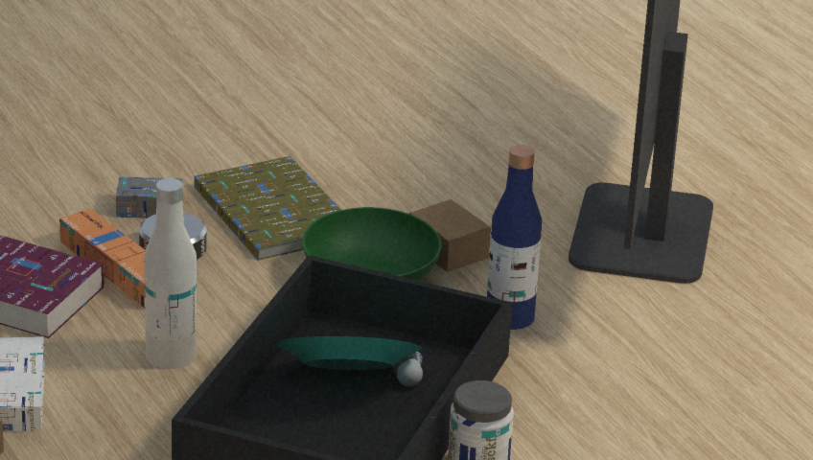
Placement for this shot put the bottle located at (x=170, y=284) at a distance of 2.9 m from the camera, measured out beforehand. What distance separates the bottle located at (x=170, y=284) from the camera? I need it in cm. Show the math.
Distance from the camera ~ 290.0 cm (from the question)
No estimate is needed, so the answer is 290.0 cm.
